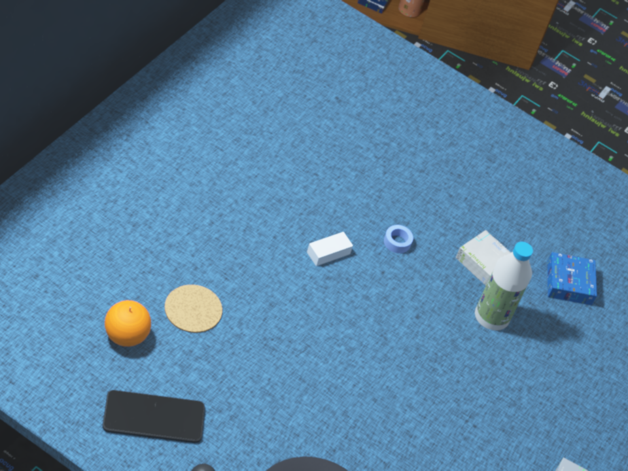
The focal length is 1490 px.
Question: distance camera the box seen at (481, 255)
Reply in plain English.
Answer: Depth: 2.59 m.

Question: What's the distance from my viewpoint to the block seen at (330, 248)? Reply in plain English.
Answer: I'd estimate 2.55 m.

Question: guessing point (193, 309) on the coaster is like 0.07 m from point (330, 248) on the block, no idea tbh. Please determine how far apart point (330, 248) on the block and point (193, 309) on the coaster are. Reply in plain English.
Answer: ~0.27 m

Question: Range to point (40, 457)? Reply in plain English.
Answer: The depth is 3.28 m.

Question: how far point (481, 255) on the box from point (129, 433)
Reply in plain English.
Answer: About 0.71 m apart.

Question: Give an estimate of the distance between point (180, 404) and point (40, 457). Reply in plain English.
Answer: About 1.07 m.

